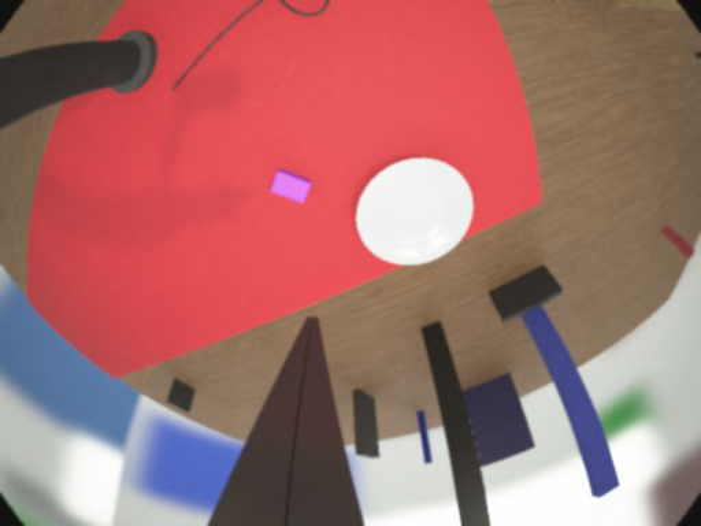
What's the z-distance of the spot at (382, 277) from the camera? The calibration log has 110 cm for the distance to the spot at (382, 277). 110 cm.
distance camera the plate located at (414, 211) 27.8 cm.
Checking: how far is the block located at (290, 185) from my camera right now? 24.5 cm.
